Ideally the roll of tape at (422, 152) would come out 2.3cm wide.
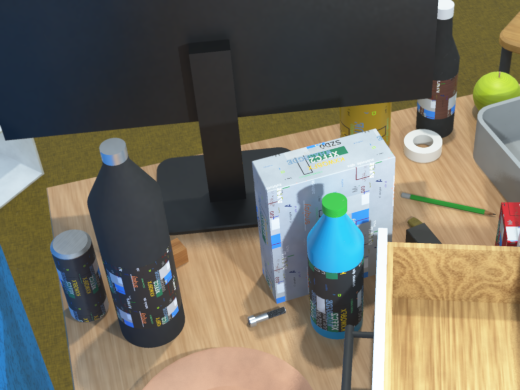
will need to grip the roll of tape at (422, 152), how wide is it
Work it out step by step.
Distance from the camera ≈ 146.1 cm
Edge pixels: (403, 145), (442, 145)
Size in pixels = 442 − 403 = 39 px
Focal length ≈ 930 px
True size = distance from the camera × size in pixels ÷ focal length = 146.1 × 39 ÷ 930 = 6.1 cm
